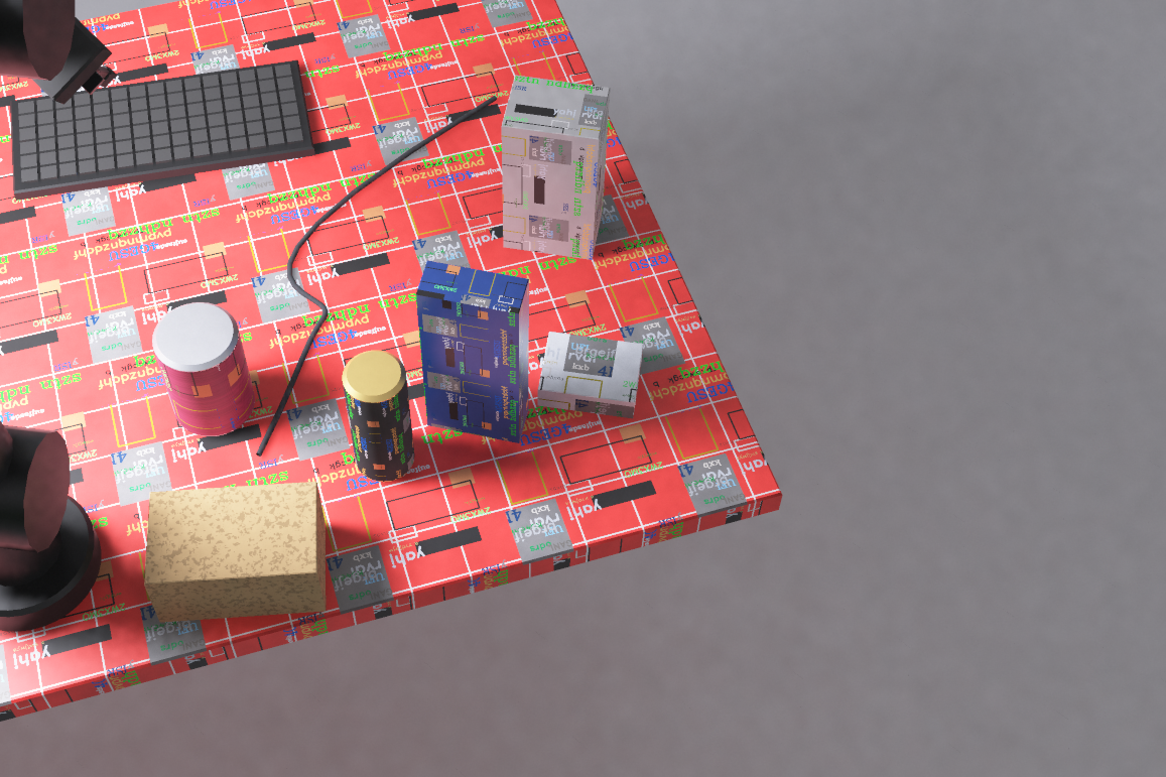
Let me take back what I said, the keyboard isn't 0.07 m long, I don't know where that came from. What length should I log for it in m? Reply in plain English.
The true length of the keyboard, not its pixel size, is 0.3 m.

